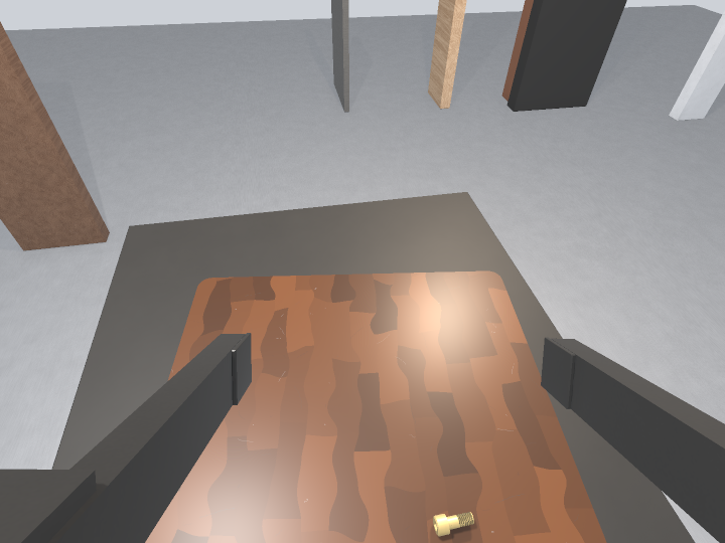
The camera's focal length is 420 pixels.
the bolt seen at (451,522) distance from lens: 14.2 inches.
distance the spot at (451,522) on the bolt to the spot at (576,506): 4.7 inches.
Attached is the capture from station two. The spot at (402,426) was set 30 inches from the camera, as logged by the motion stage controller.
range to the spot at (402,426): 30 inches.
